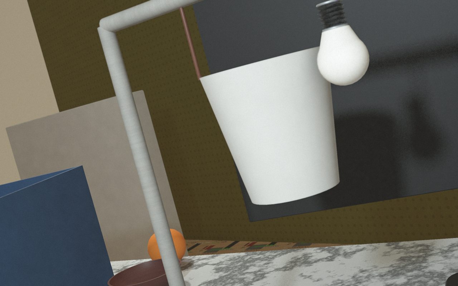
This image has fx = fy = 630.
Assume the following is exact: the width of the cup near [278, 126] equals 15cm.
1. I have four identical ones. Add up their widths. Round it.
60cm
